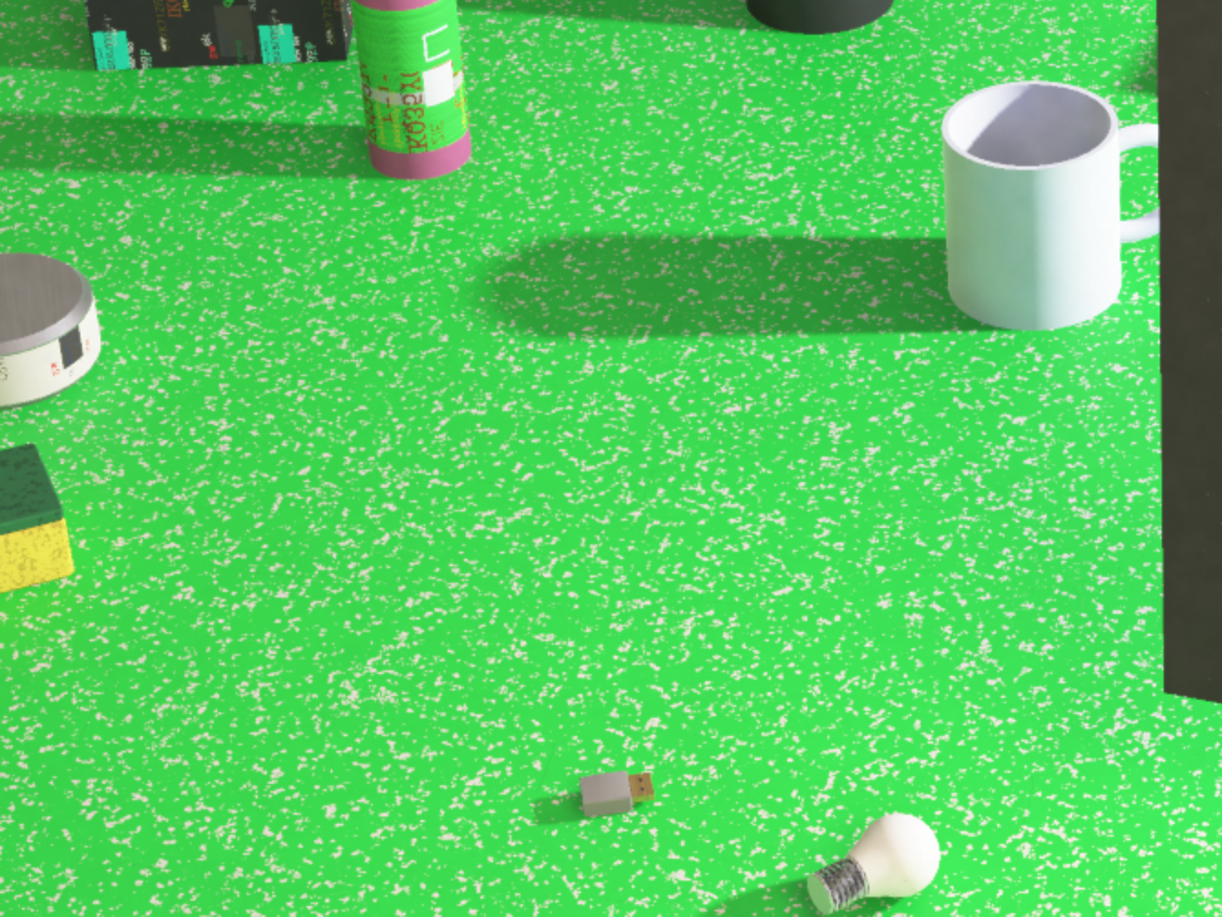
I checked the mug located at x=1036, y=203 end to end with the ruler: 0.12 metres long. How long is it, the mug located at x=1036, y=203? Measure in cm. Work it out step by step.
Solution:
True span ≈ 12.0 cm (from the question)
So the length is 12.0 cm.
